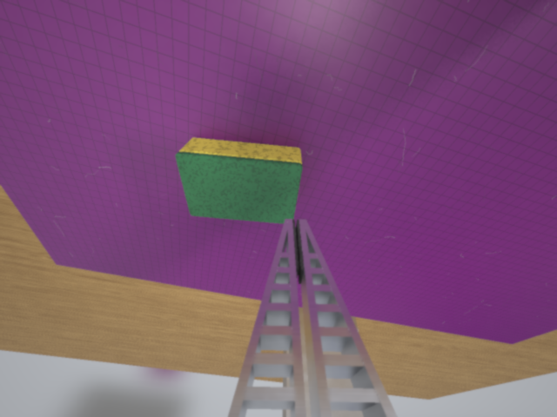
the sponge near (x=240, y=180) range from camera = 177 mm.
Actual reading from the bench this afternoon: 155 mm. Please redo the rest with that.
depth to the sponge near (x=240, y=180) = 155 mm.
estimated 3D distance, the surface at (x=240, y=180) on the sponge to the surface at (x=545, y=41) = 208 mm.
